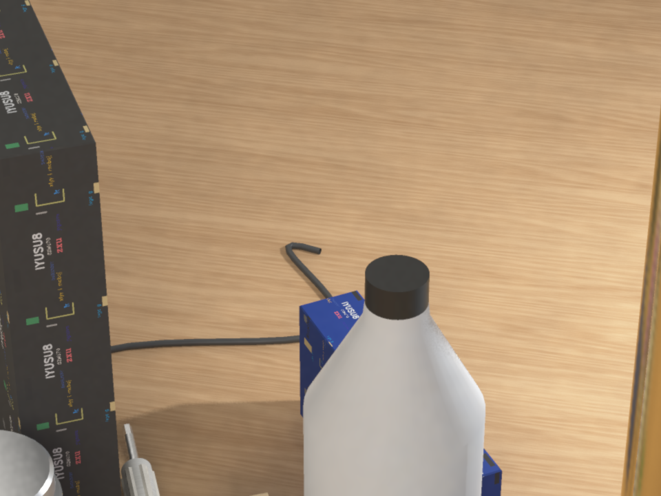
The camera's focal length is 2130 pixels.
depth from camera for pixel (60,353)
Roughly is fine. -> 116 cm
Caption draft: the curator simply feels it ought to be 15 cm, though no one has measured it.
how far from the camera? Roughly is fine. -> 116 cm
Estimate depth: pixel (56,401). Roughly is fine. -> 118 cm
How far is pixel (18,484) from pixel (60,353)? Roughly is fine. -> 8 cm
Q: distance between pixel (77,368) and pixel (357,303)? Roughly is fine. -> 24 cm
